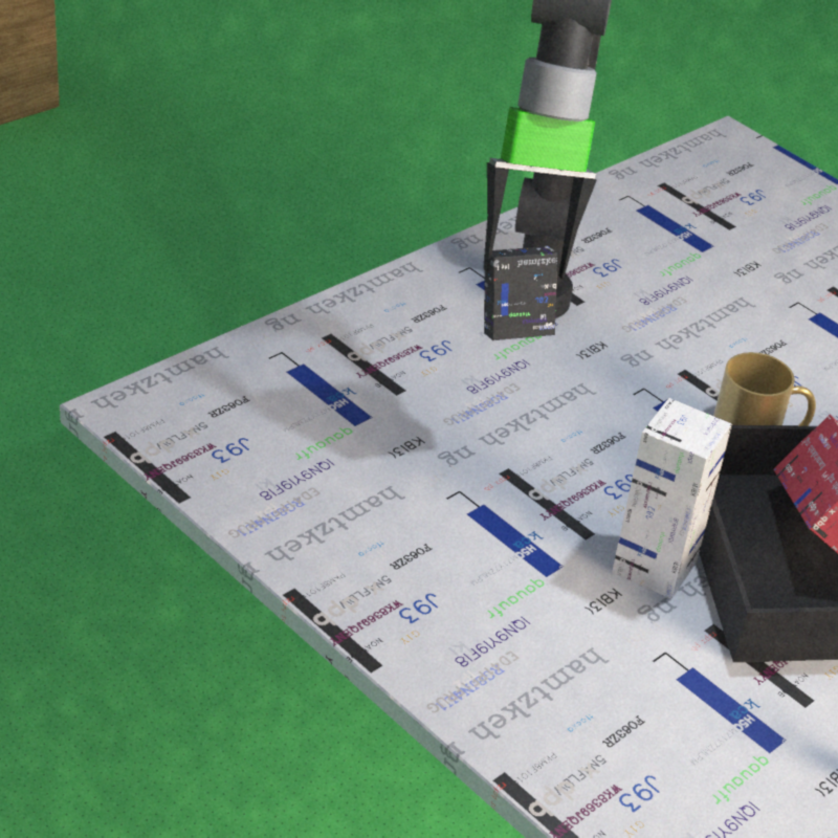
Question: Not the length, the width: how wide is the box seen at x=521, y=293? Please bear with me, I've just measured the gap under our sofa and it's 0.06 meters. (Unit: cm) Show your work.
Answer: Depth ≈ 189.4 cm
Endpoints: (484, 293), (555, 293)
Span in the image = 555 - 484 = 71 px
Focal length ≈ 1780 px
True span = depth × span in the image / focal length = 189.4 × 71 / 1780 = 7.6 cm
